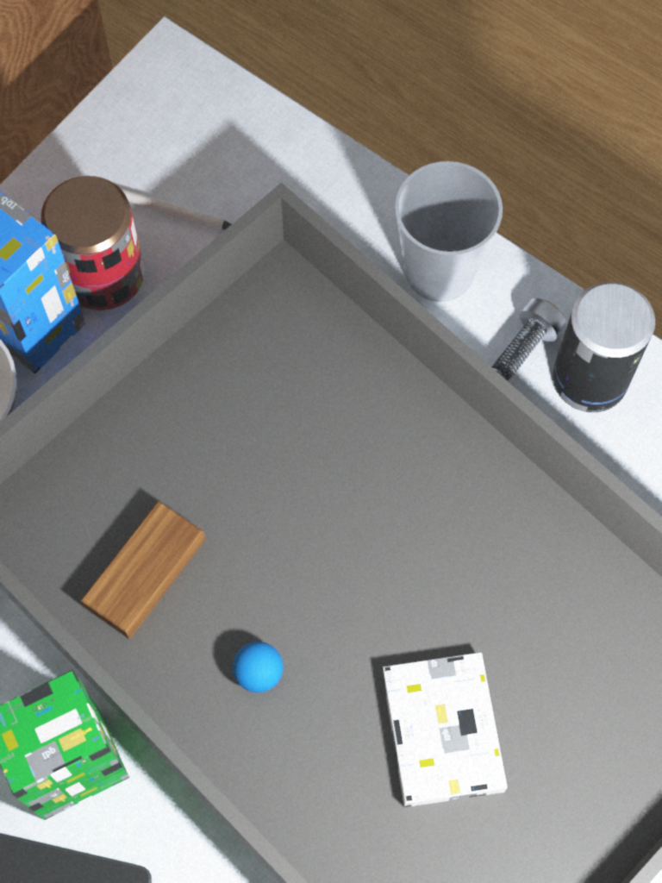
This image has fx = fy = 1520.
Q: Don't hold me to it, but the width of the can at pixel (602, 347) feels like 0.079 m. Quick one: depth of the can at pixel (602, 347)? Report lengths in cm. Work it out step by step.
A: Actual size: about 6.4 cm
Opposite edges: (563, 334), (640, 360)
Size in pixels = sqrt((640 - 563)^2 + (360 - 334)^2) = 81 px
Distance = focal length * actual size / size in pixels = 1520 * 6.4 / 81 = 120.1 cm
